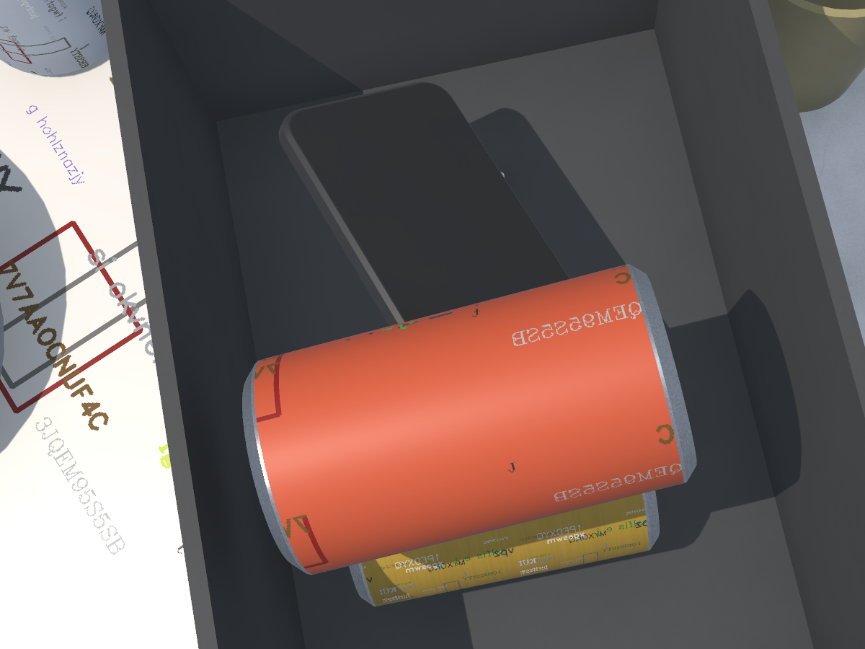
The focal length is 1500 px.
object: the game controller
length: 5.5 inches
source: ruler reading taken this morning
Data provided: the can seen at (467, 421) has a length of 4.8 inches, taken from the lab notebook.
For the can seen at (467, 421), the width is 2.5 inches.
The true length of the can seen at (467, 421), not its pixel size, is 4.8 inches.
